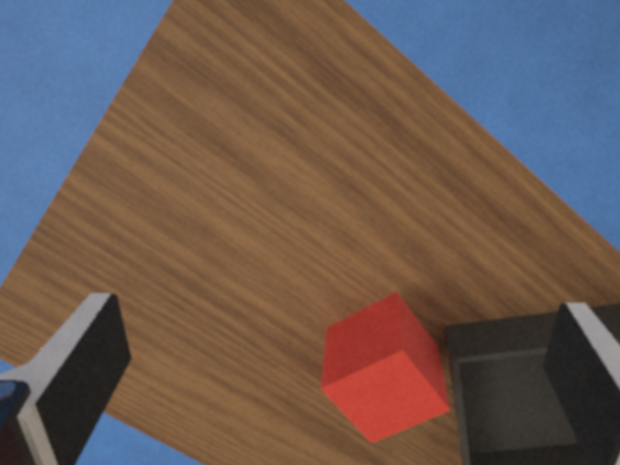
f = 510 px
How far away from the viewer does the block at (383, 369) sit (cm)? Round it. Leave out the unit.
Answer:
27
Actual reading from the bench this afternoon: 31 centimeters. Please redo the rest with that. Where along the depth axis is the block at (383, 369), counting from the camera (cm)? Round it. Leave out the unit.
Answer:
31
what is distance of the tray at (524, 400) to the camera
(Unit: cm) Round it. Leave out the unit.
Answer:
39
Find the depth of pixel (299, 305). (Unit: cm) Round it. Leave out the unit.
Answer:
37
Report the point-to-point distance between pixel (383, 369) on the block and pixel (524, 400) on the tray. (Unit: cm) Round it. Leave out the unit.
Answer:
15
